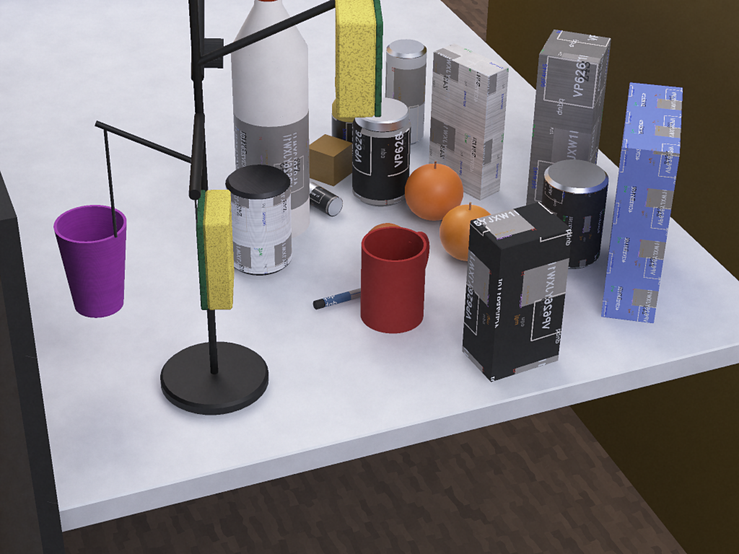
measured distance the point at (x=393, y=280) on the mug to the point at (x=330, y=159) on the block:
1.1 feet
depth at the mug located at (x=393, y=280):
5.1 feet
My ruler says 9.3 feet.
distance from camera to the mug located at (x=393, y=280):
9.3 feet
